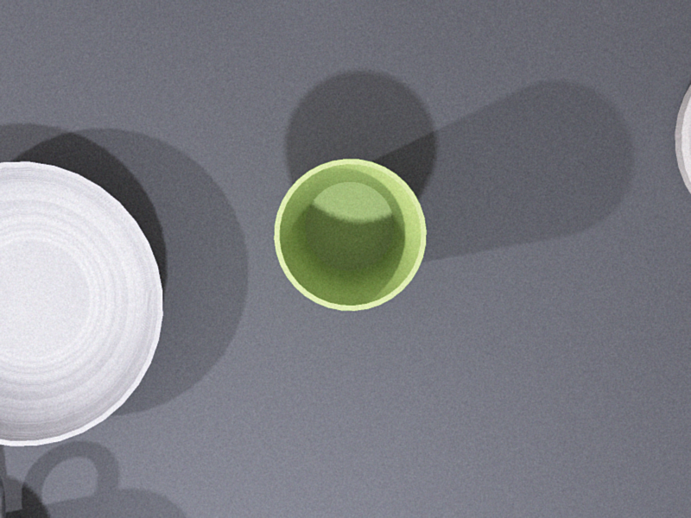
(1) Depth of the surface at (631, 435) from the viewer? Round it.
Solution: Roughly 1.4 metres from the viewpoint.
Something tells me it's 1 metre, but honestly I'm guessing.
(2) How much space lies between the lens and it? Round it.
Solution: The camera is 1.4 metres from the surface at (631, 435).
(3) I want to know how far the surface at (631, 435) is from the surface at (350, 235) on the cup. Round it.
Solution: roughly 0.2 metres
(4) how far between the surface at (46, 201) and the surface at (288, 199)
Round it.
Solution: Around 0.2 metres.
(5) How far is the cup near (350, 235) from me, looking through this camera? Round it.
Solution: Roughly 1.4 metres from the viewpoint.
